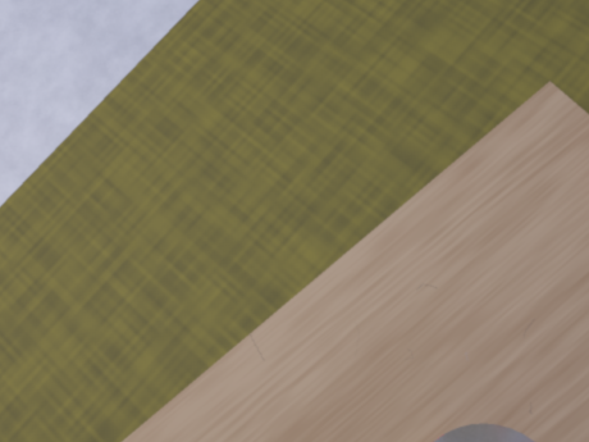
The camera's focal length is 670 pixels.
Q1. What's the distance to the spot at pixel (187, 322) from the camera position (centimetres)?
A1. 38.8 cm

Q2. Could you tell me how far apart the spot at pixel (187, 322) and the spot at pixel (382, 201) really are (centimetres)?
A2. 13.4 cm

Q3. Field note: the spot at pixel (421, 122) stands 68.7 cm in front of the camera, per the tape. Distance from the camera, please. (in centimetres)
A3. 68.7 cm

